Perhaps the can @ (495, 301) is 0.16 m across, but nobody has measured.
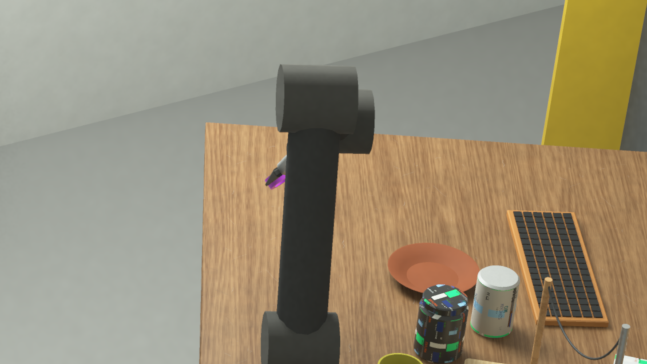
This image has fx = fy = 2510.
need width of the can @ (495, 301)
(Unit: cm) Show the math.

Depth ≈ 436.7 cm
Opposite edges: (474, 298), (515, 305)
Size in pixels = √((515 - 474)² + (305 - 298)²) = 42 px
True size = depth · size in pixels / focal length = 436.7 · 42 / 2510 = 7.3 cm
